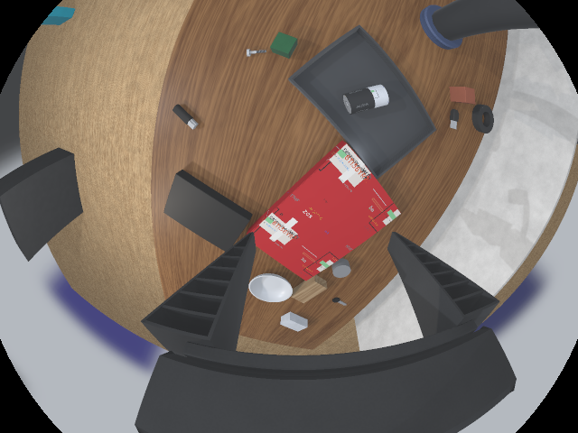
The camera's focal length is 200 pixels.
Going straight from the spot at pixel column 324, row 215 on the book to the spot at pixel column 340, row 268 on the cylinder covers 14.3 centimetres.
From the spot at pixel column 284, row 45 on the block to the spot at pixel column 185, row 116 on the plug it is 19 centimetres.
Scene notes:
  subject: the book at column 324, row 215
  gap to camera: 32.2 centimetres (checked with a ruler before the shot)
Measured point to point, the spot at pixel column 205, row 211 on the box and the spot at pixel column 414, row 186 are 39.4 centimetres apart.
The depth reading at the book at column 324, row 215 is 32.2 centimetres.
